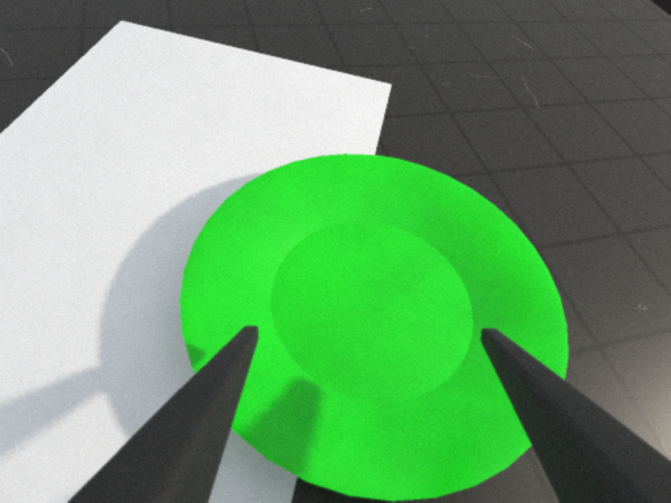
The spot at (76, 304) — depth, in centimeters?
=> 19.1
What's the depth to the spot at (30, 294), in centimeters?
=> 19.1
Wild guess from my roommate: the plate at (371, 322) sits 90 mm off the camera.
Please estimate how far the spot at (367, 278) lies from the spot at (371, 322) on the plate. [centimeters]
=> 2.3
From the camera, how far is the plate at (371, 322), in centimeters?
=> 19.9
